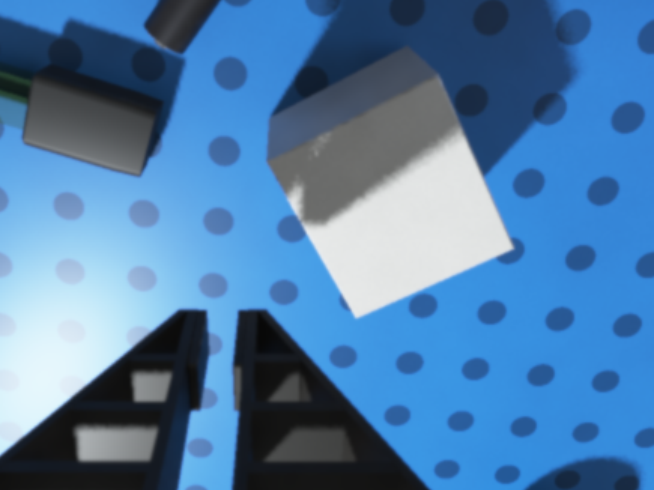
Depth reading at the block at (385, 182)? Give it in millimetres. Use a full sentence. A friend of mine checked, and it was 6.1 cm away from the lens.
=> The camera sees the block at (385, 182) at a depth of 61 millimetres.
